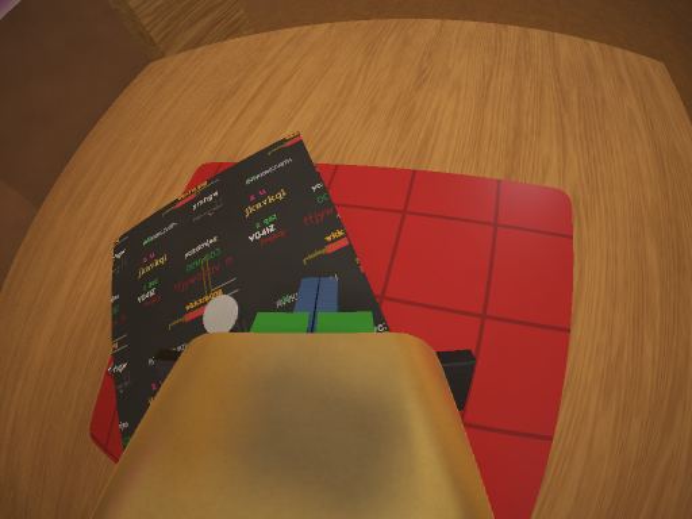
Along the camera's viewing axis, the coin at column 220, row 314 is 15.5 cm out.
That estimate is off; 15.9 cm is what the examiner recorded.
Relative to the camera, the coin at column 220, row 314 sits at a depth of 15.9 cm.
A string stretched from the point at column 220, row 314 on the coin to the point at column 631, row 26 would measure 252.9 cm.
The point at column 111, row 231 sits 28 cm from the camera.
